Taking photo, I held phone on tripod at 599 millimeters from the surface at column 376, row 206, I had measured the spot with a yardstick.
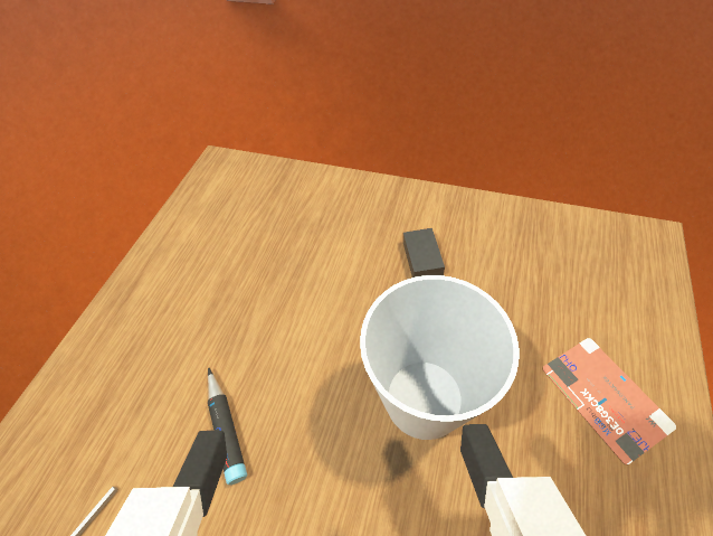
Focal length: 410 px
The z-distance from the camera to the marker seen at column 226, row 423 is 419 millimeters.
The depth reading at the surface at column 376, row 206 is 599 millimeters.
